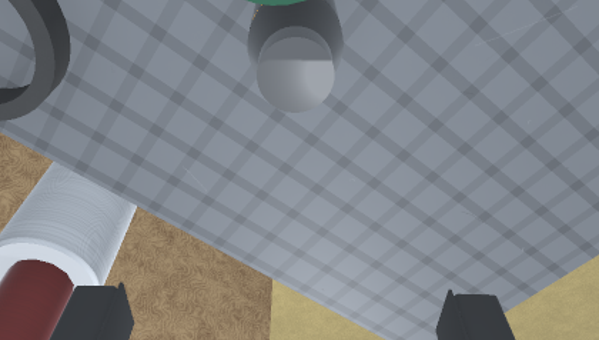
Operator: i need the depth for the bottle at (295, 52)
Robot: 18.4 cm.
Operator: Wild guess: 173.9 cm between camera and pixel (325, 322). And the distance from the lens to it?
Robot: 181.6 cm.
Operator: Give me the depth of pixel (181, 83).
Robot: 30 cm.
